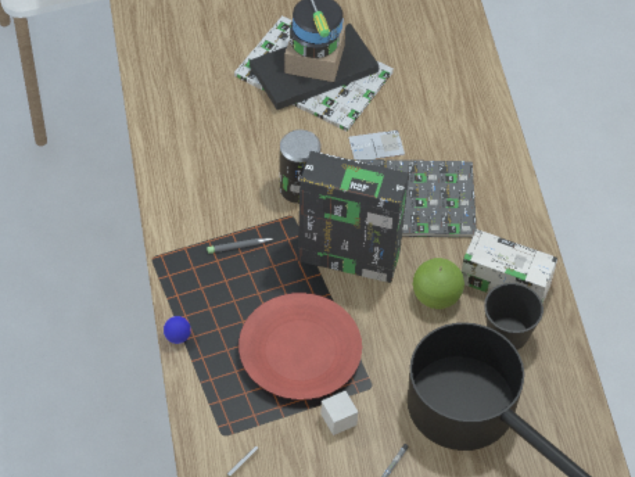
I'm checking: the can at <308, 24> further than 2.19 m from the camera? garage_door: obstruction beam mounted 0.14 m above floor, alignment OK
Yes.
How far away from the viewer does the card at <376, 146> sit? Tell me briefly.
Close to 2.88 m.
